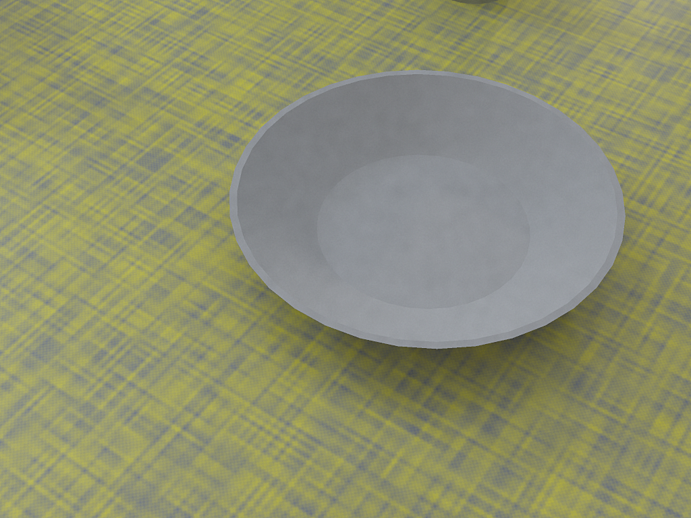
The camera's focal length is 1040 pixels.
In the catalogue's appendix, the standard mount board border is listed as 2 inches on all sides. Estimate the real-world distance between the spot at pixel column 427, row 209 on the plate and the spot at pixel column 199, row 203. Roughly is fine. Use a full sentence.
A string stretched from the spot at pixel column 427, row 209 on the plate to the spot at pixel column 199, row 203 would measure 4 inches.
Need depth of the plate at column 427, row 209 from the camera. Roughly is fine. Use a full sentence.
The depth of the plate at column 427, row 209 is 17 inches.
